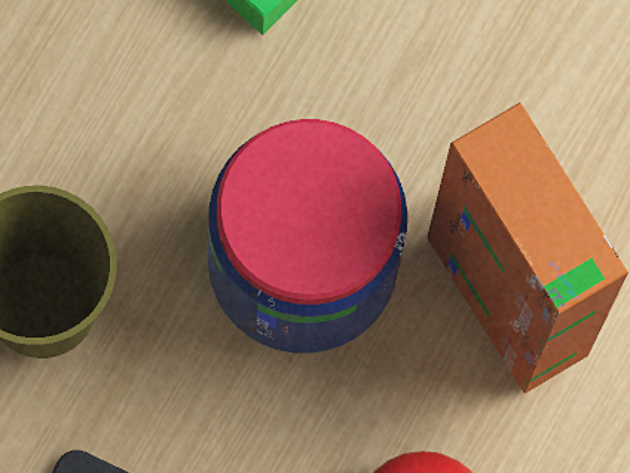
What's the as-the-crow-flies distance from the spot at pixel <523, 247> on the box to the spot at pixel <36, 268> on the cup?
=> Straight line: 0.3 metres.
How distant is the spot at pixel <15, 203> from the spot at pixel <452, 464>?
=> About 0.2 metres, straight-line.
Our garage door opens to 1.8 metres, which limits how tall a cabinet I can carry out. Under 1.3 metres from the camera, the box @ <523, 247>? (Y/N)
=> N
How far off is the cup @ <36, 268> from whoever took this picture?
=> The depth is 2 metres.
